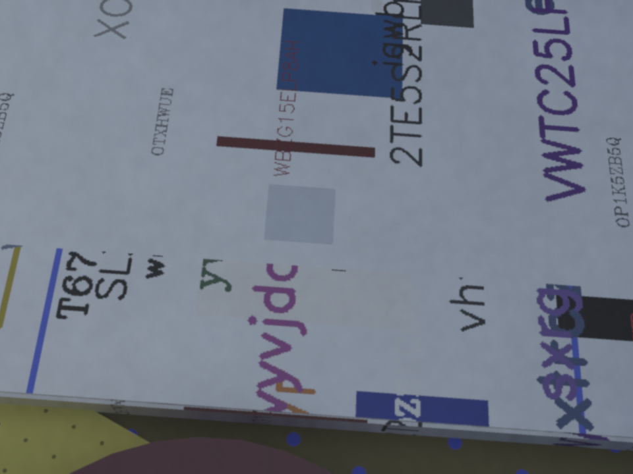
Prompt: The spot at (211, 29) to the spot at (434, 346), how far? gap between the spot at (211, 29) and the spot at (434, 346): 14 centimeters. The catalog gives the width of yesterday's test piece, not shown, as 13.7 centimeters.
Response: 14 centimeters

